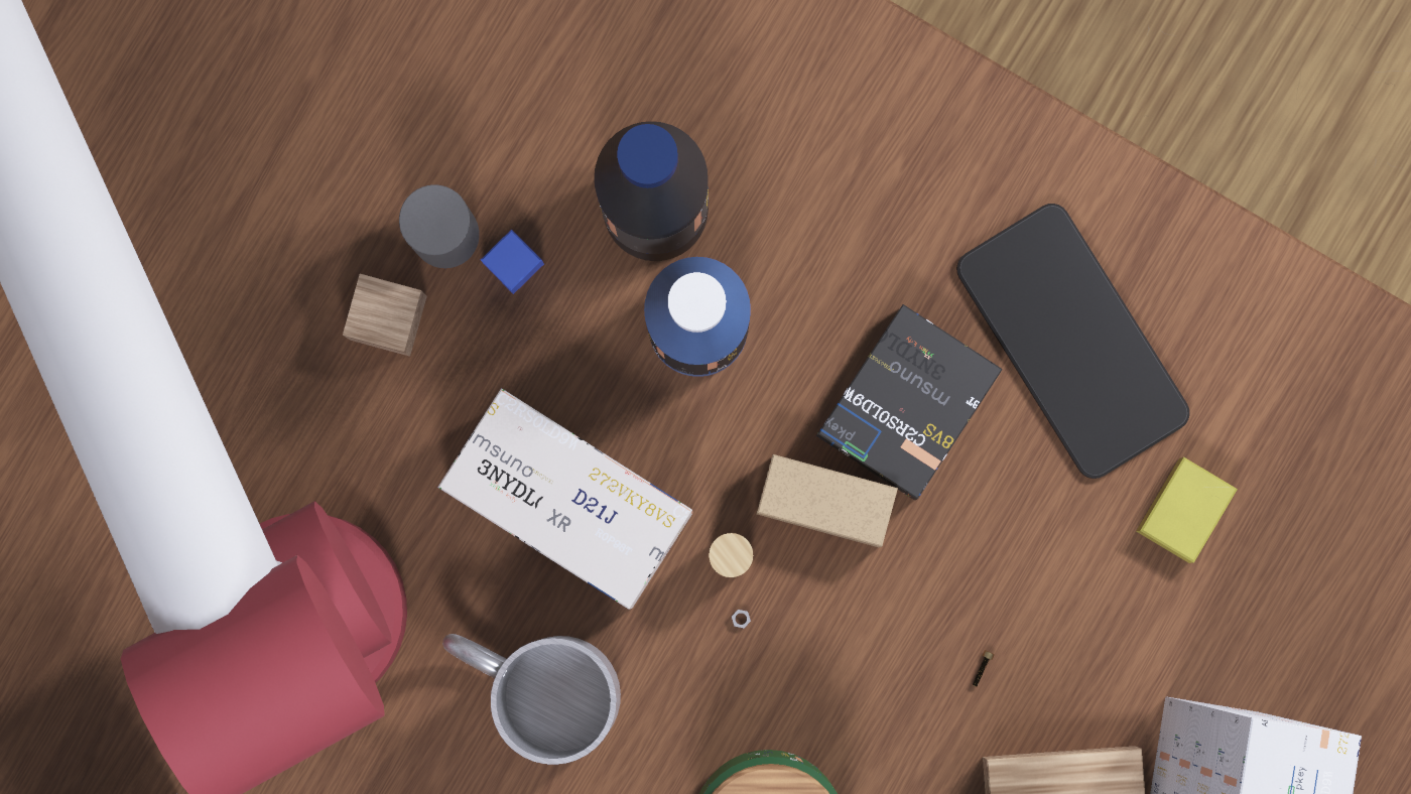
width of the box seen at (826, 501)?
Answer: ~0.03 meters.
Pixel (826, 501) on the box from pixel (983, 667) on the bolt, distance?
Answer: ~0.13 meters.
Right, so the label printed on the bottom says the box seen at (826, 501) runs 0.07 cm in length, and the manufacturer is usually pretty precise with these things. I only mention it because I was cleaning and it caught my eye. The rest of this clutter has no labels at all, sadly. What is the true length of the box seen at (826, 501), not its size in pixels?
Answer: 0.07 cm can't be right. It looks like about 0.07 meters.
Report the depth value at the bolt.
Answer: ~1.79 meters.
